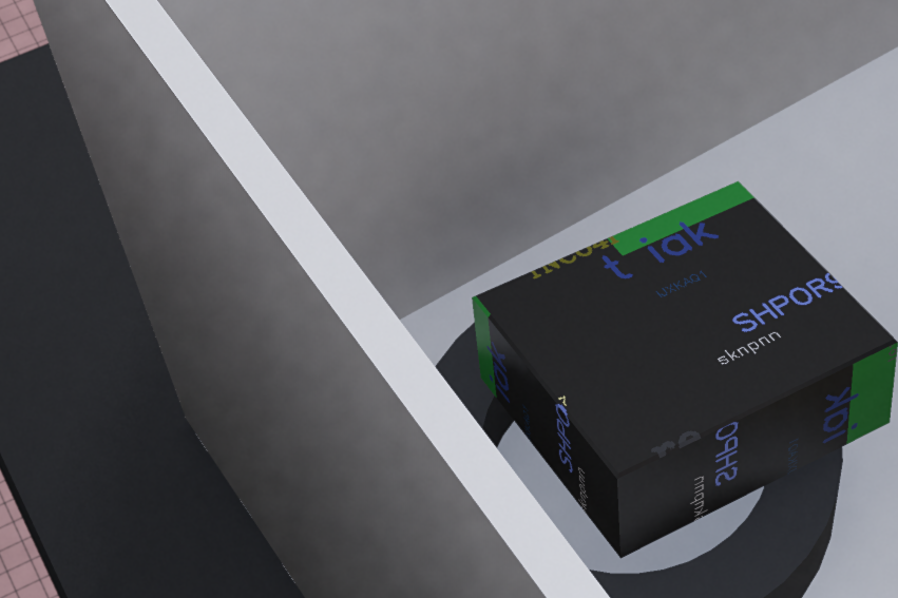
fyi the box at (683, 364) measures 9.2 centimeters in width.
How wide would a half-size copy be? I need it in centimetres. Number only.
4.6

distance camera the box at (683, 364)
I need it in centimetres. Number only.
51.2

